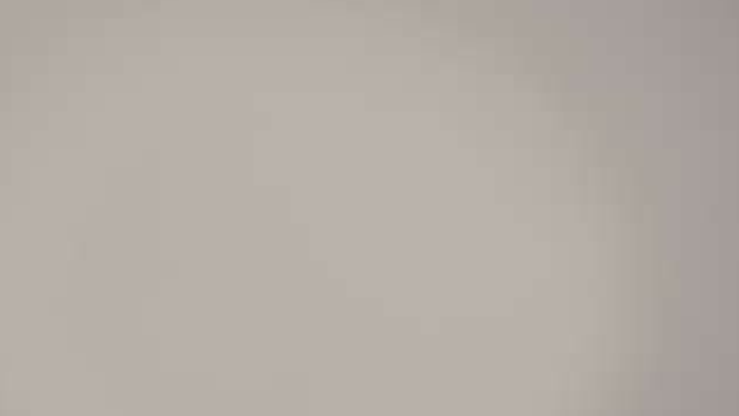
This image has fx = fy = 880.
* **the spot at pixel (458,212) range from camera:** 12.3 cm
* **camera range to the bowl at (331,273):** 12.8 cm
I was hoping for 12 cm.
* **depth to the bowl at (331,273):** 12.8 cm
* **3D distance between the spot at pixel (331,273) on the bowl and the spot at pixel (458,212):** 2.1 cm
